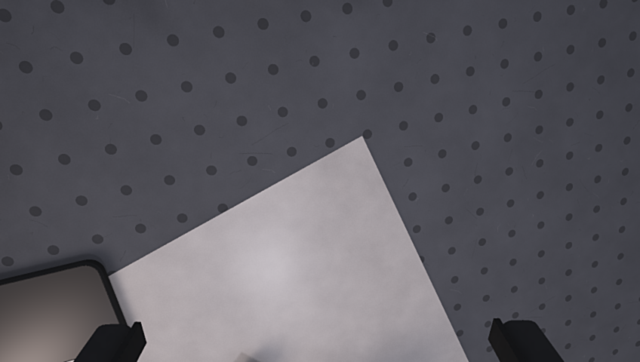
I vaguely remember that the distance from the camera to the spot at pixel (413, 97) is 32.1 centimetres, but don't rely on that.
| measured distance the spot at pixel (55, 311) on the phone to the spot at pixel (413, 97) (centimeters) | 31.9 |
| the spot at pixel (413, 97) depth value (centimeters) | 28.4 |
